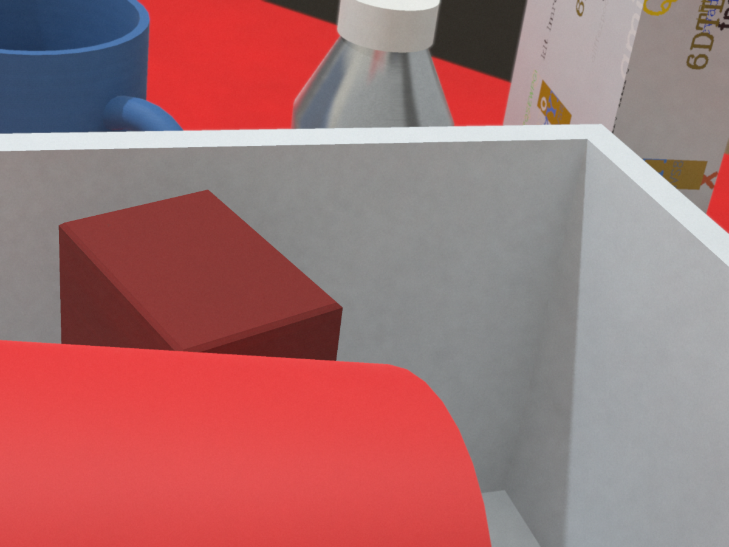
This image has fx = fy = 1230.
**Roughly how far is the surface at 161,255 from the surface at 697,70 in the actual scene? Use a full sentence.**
Measured in 3D, the distance from the surface at 161,255 to the surface at 697,70 is 18.8 centimetres.

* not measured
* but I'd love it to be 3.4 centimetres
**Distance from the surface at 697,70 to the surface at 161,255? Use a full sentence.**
From the surface at 161,255 to the surface at 697,70 it is 18.8 centimetres.

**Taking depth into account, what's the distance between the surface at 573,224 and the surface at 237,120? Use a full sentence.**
The vector from the surface at 573,224 to the surface at 237,120 has a length of 30.4 centimetres.

